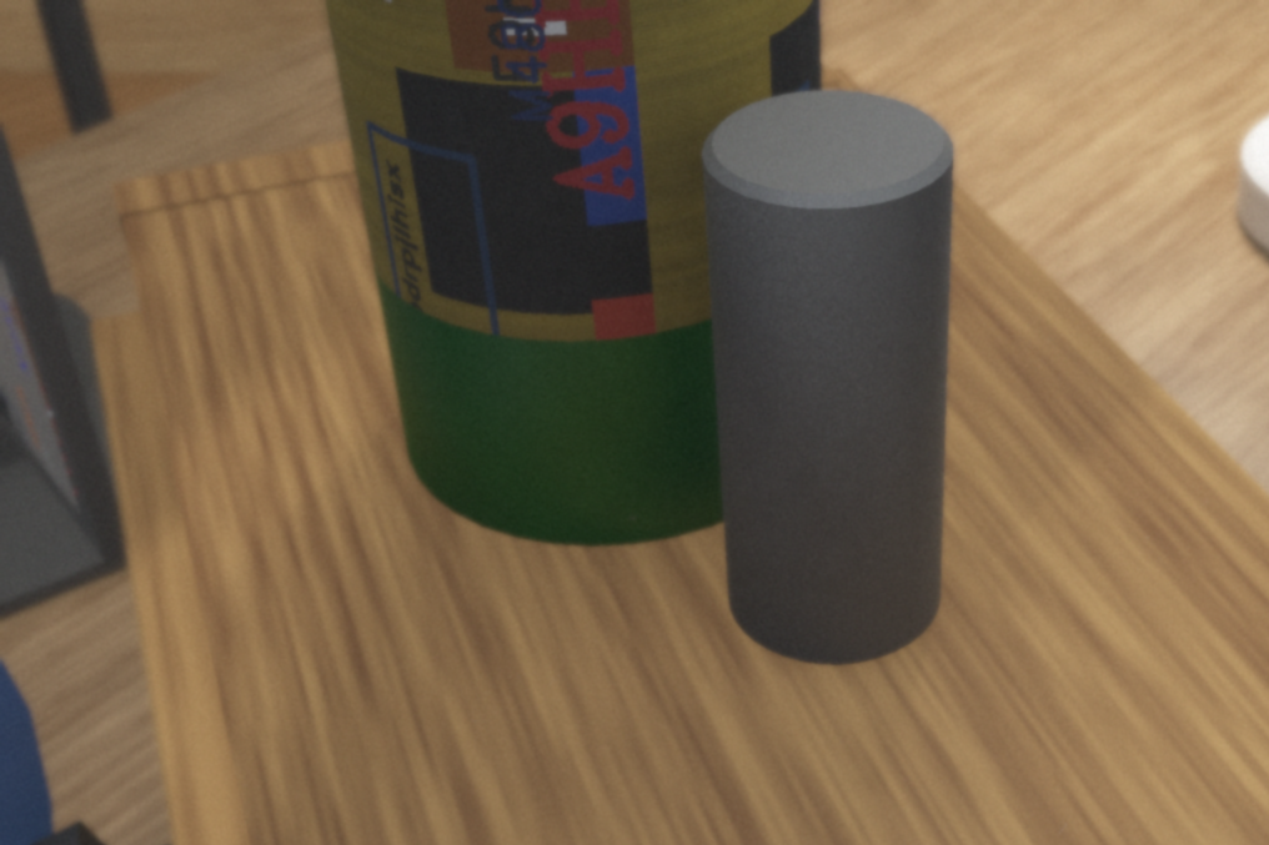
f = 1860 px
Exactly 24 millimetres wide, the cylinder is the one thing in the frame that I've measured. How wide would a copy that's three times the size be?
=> 72 millimetres
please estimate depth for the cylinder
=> Approximately 185 millimetres
